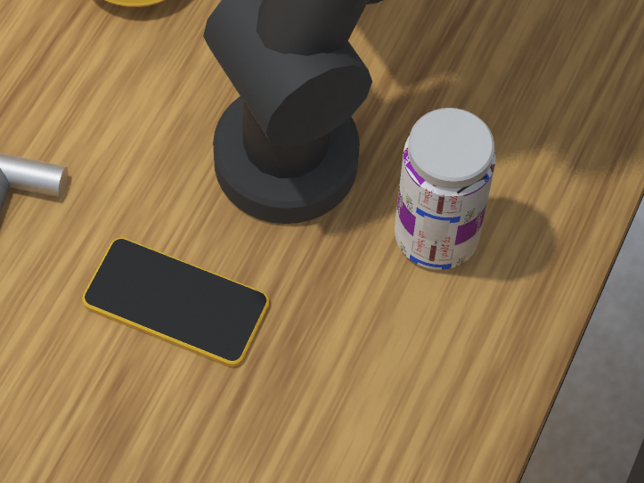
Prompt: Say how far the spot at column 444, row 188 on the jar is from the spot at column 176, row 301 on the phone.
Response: 0.25 meters

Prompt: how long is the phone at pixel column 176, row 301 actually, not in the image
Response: 0.14 meters

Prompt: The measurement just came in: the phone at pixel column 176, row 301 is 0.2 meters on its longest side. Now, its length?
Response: 0.2 meters

